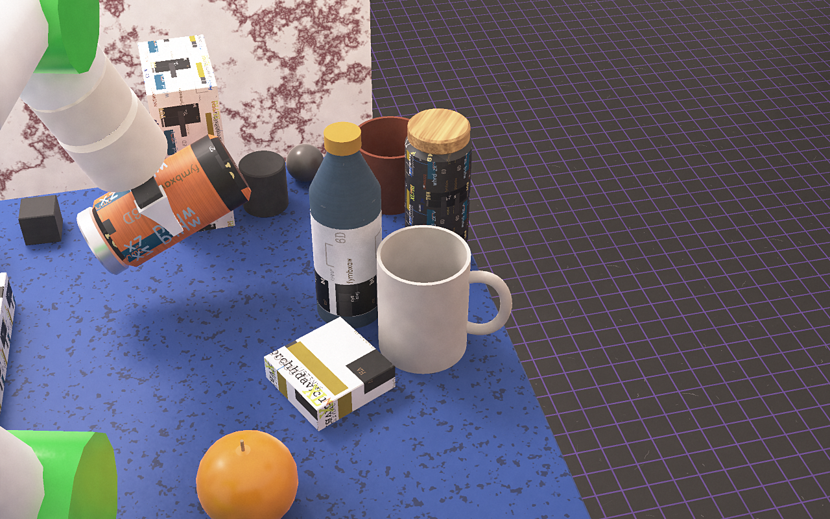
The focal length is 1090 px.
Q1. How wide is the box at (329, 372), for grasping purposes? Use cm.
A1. The span of the box at (329, 372) from edge to edge is 8.4 cm.

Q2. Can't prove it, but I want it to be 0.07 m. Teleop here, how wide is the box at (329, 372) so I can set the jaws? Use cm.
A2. The physical width of the box at (329, 372) comes out to 8.4 cm.

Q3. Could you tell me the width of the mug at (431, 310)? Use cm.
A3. The physical width of the mug at (431, 310) comes out to 11.1 cm.

